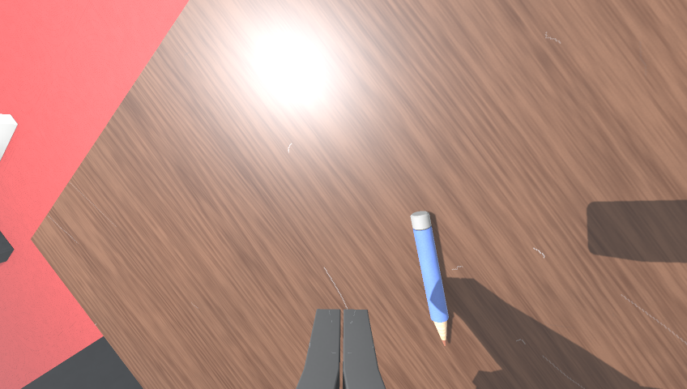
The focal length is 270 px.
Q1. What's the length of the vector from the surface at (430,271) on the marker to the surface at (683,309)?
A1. Approx. 133 mm.

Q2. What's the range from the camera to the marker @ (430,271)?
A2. Approx. 174 mm.

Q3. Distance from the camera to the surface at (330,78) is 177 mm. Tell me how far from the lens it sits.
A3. 177 mm.

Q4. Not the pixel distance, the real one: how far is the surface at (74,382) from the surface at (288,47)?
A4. Approx. 1770 mm.

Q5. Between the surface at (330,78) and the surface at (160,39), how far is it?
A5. Approx. 1498 mm.

